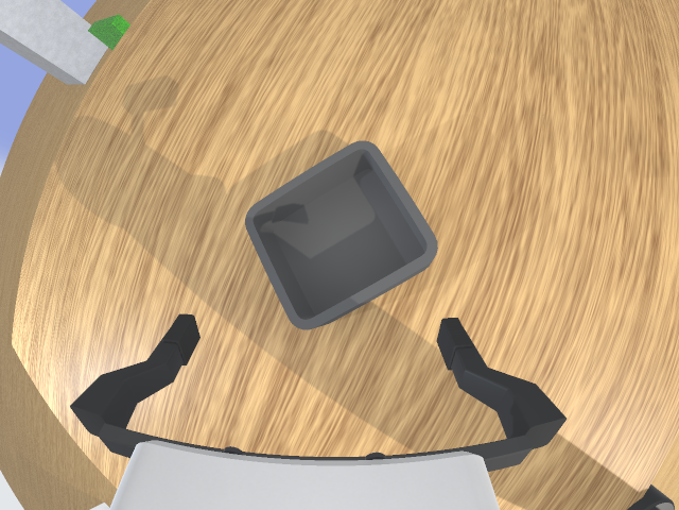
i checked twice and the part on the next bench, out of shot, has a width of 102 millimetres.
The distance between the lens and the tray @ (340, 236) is 245 millimetres.
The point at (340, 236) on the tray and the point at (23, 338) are 590 millimetres apart.
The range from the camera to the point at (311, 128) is 267 millimetres.
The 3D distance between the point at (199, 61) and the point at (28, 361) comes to 564 millimetres.
